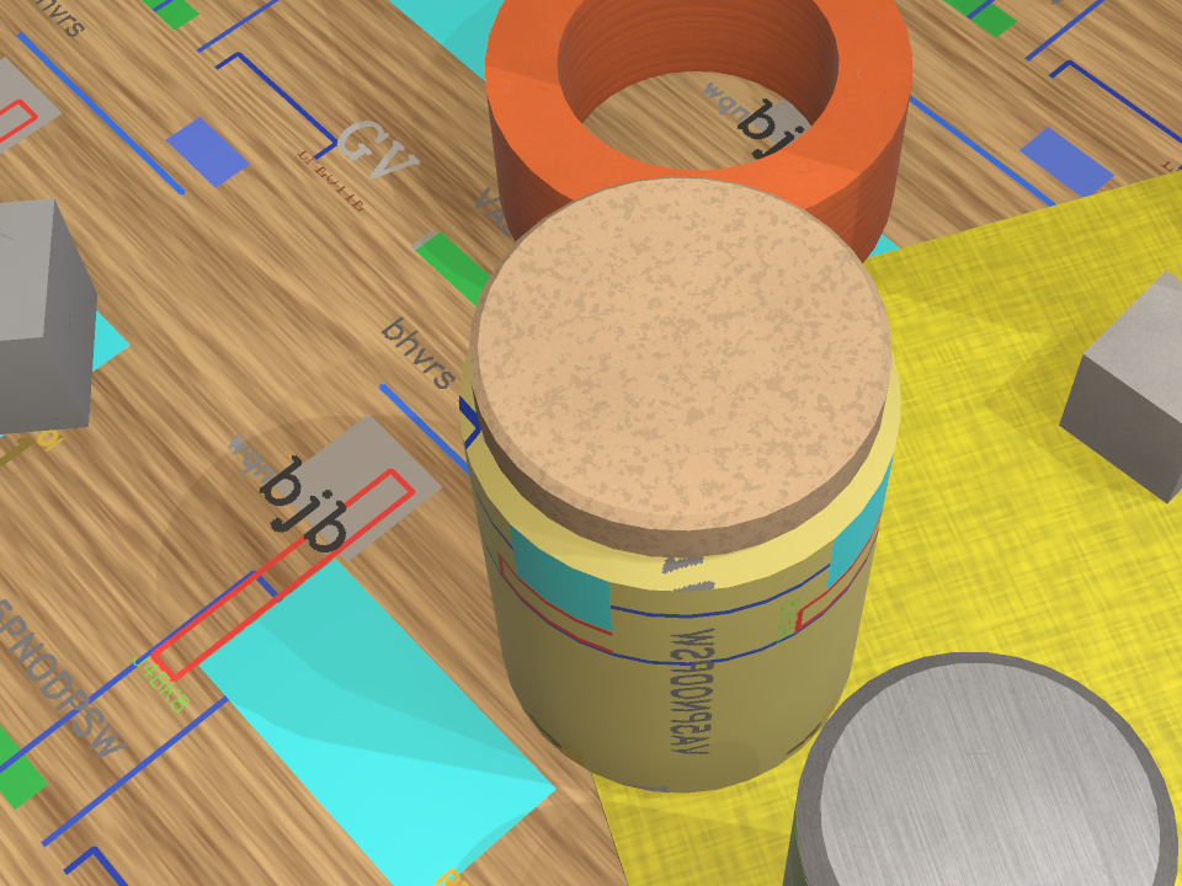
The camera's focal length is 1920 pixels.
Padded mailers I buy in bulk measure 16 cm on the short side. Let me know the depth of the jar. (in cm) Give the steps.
Physical span ≈ 8.5 cm
Edge pixels: (463, 441), (880, 523)
Span in the image = √((880 - 463)² + (523 - 441)²) = 425 px
Distance from the camera = focal length · physical span / span in the image = 1920 · 8.5 / 425 = 38.4 cm
